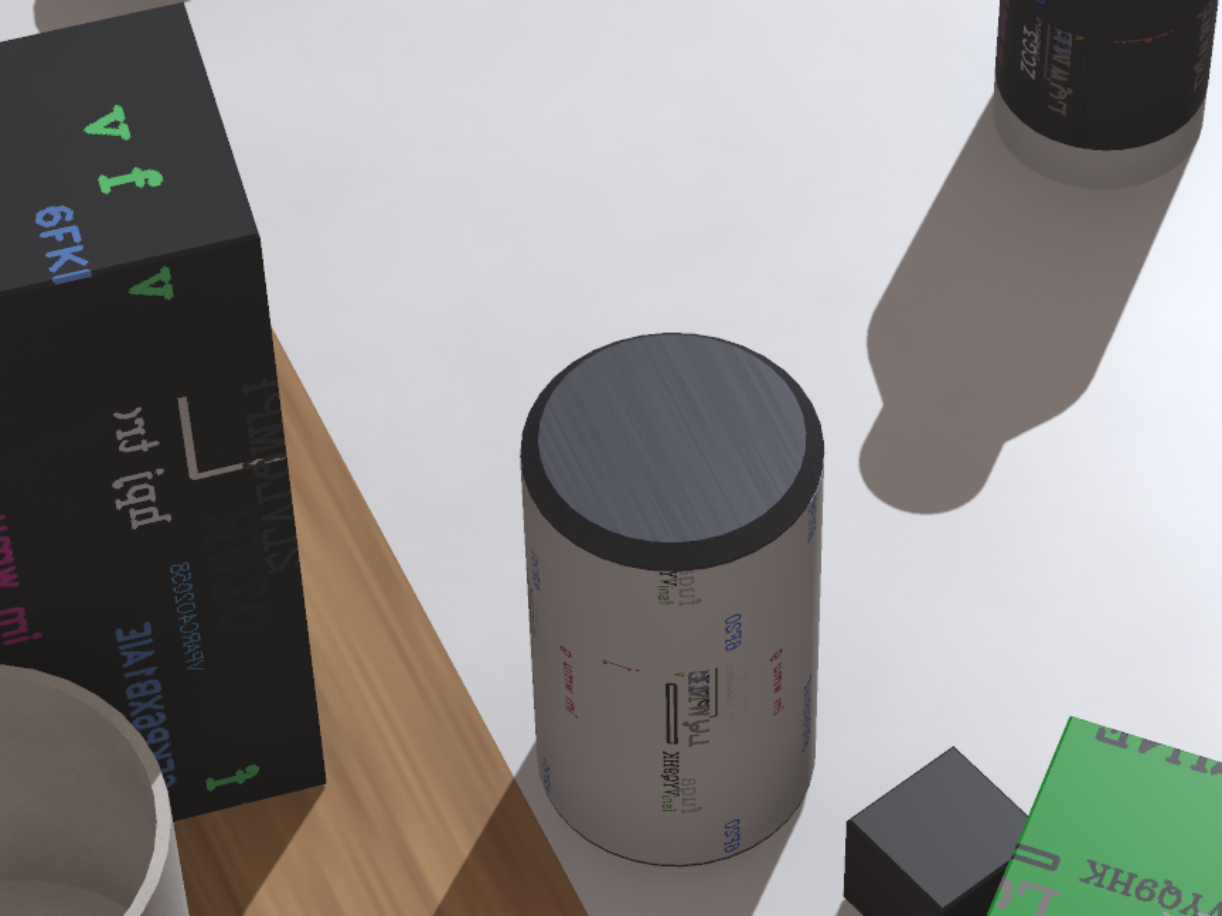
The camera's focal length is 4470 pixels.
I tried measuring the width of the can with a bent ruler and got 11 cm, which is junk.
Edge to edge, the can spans 6 cm.
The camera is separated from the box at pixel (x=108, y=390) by 93 cm.
